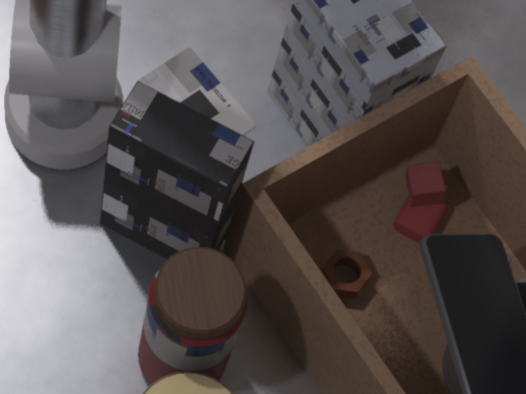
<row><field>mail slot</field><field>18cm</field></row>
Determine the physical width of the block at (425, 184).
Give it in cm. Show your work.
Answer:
Depth ≈ 120.9 cm
Opposite edges: (407, 186), (442, 181)
Size in pixels = √((442 − 407)² + (186 − 181)²) = 35 px
Focal length ≈ 1620 px
Actual size = depth × size in pixels / focal length = 120.9 × 35 / 1620 = 2.6 cm
